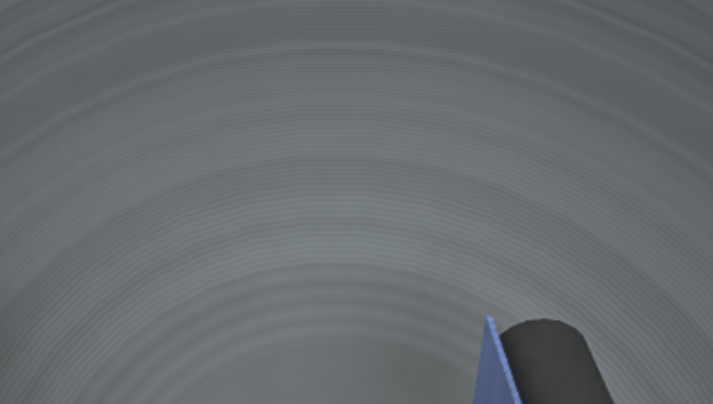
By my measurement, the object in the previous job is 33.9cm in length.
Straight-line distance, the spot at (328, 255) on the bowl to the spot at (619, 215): 5.4cm.
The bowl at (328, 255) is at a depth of 21.6cm.
